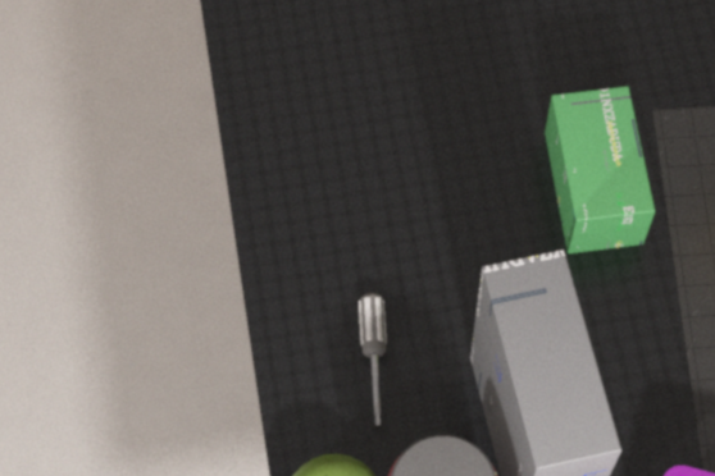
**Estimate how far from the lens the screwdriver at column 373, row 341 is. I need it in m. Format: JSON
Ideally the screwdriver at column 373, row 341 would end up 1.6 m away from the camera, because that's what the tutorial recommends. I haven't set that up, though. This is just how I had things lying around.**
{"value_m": 1.37}

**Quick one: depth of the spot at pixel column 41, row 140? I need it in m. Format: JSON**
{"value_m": 2.54}

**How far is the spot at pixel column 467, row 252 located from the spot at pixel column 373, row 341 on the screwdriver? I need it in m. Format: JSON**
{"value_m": 0.12}

